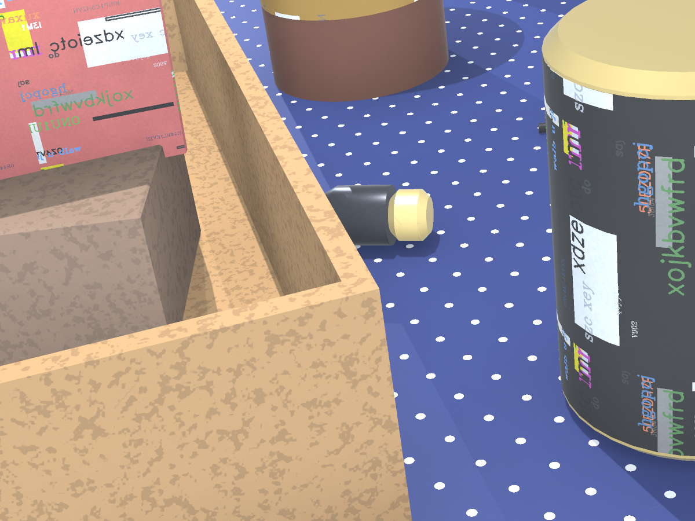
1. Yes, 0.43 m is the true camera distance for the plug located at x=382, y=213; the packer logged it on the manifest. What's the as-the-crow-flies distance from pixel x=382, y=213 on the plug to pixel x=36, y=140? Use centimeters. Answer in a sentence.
It comes to 12.1 centimeters.
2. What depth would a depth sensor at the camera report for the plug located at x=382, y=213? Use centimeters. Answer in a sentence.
The camera is 43 centimeters from the plug located at x=382, y=213.
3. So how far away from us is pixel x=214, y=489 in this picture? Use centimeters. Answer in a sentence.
The depth is 28.7 centimeters.
